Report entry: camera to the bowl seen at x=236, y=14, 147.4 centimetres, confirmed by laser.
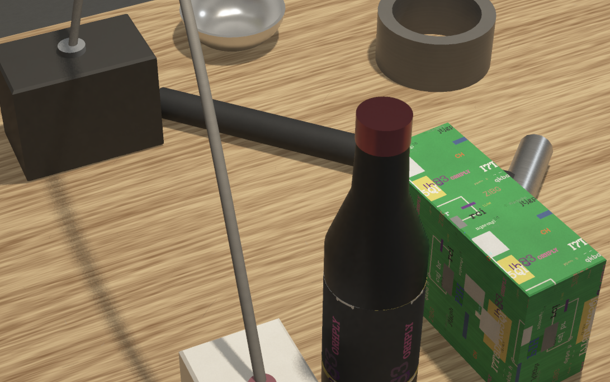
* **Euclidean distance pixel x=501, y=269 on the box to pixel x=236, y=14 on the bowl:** 60.9 centimetres
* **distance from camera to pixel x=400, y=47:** 135.4 centimetres
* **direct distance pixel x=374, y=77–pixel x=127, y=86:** 29.7 centimetres
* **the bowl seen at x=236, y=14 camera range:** 147.4 centimetres
